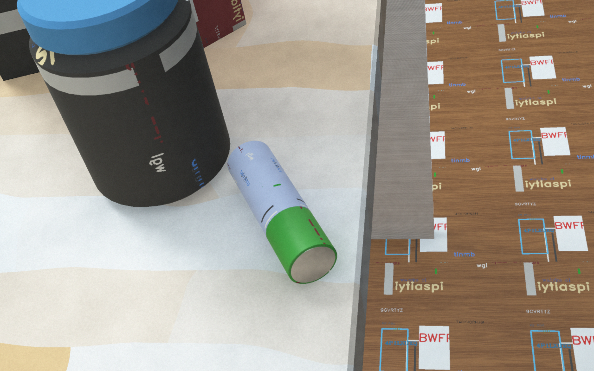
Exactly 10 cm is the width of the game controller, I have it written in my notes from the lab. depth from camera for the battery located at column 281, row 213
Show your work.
Physical size: about 2.0 cm
Endpoints: (259, 225), (301, 198)
Size in pixels = sqrt((301 - 259)^2 + (225 - 198)^2) = 50 px
Focal length: about 760 px
Distance = focal length * physical size / size in pixels = 760 * 2.0 / 50 = 30.4 cm
